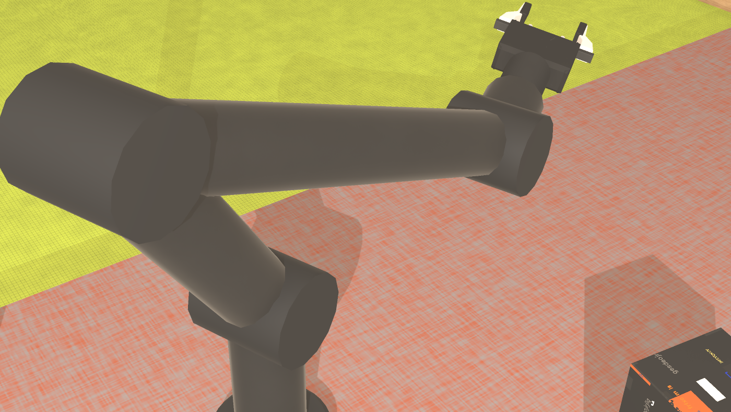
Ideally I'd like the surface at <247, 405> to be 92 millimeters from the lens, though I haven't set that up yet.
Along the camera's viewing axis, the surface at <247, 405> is 724 millimeters out.
